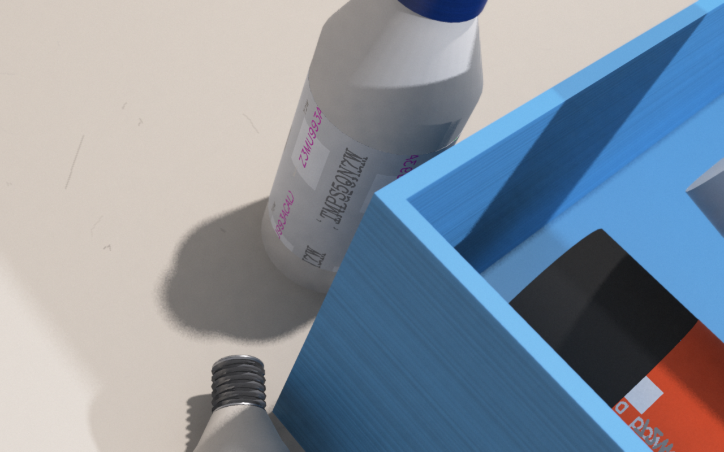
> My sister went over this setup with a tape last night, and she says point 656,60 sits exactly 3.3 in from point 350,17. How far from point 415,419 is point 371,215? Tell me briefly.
Straight-line distance, point 371,215 to point 415,419: 1.9 in.
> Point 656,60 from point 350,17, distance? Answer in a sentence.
The distance from point 656,60 to point 350,17 is 3.3 in.
